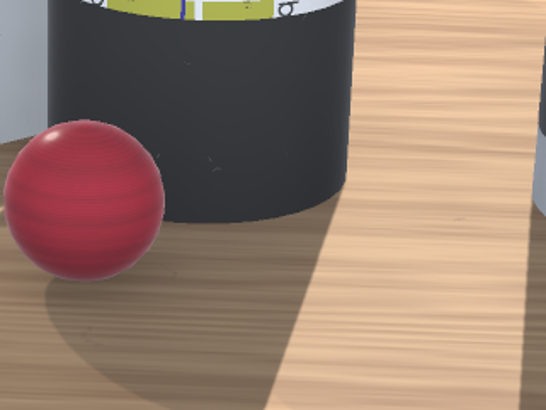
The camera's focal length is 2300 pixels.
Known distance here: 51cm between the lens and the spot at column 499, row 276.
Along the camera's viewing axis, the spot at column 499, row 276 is 51cm out.
